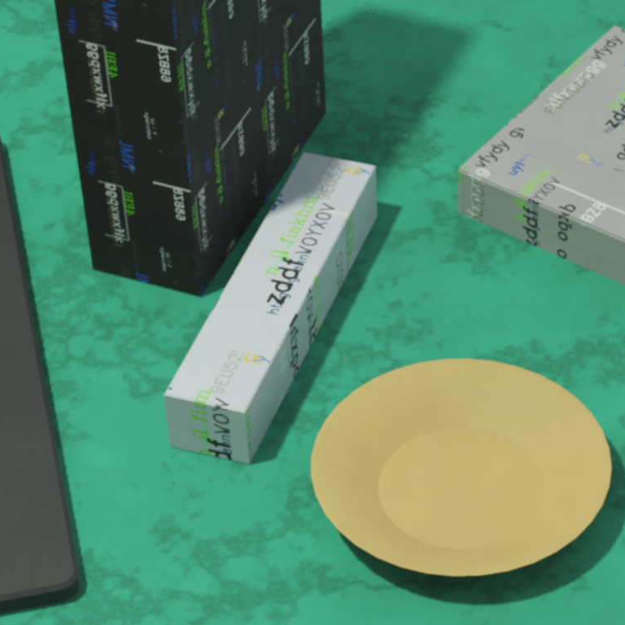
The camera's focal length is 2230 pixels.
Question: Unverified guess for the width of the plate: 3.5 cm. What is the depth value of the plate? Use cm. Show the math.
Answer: Physical size ≈ 14.1 cm
Edges: (312, 467), (611, 467)
Size in the image = 611 - 312 = 299 px
Distance = focal length × physical size / size in the image = 2230 × 14.1 / 299 = 105.2 cm
